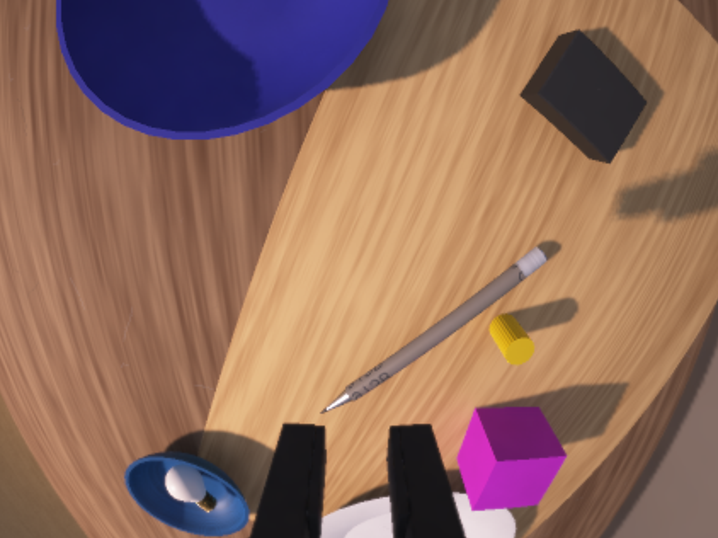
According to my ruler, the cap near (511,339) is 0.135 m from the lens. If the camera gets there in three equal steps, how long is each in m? 0.045 m
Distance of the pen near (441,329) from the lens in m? about 0.145 m
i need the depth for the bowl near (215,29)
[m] about 0.108 m
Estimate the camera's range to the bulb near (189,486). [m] about 0.156 m
